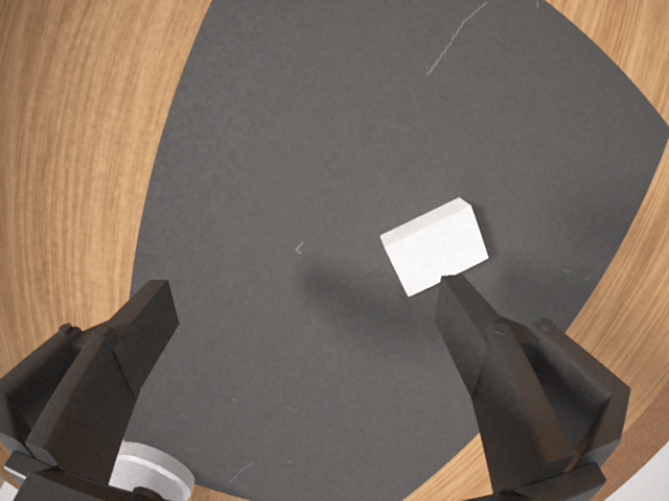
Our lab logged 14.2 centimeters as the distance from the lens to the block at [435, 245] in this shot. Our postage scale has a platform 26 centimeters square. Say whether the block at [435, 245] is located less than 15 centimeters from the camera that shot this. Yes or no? Yes
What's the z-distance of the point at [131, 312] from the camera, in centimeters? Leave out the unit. 8.1
